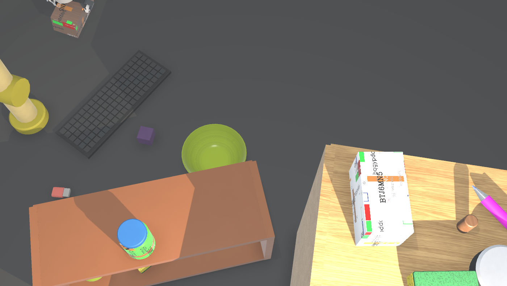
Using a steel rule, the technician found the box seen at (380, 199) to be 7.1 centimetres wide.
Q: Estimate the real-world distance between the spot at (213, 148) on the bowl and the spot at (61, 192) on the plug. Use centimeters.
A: about 33.7 centimetres
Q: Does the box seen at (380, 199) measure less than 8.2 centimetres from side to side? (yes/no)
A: yes
